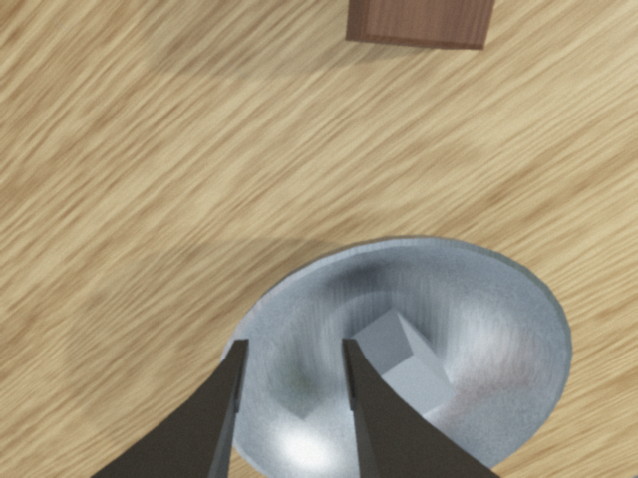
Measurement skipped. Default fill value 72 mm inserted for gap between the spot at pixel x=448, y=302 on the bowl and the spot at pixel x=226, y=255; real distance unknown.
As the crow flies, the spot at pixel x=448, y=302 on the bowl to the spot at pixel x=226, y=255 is 122 mm.
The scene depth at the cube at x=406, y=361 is 181 mm.
